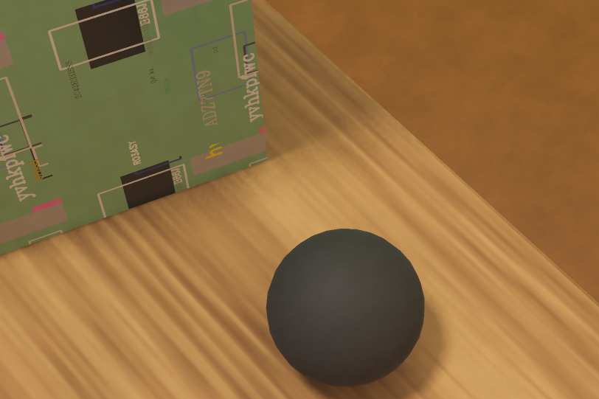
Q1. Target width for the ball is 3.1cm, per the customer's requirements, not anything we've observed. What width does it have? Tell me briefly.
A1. 4.3cm or so.

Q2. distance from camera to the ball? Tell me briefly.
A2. Somewhere near 33.7cm.

